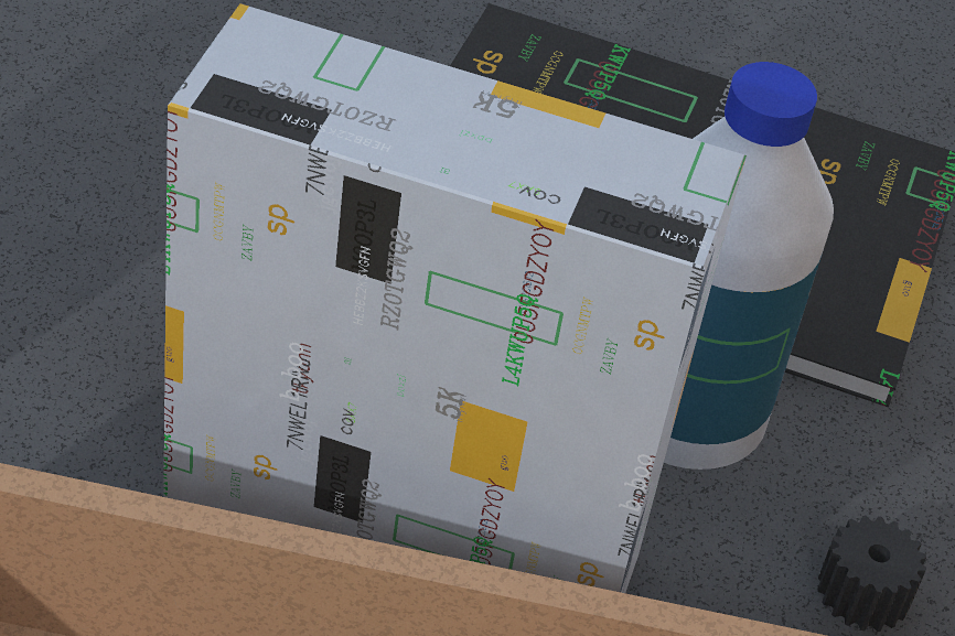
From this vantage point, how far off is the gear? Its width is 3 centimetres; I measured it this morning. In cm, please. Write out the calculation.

Real size ≈ 3.0 cm (given)
Edge pixels: (826, 556), (916, 590)
Size in the image = √((916 - 826)² + (590 - 556)²) = 96 px
Focal length ≈ 2080 px
Distance = focal length × real size / size in the image = 2080 × 3.0 / 96 = 65.0 cm
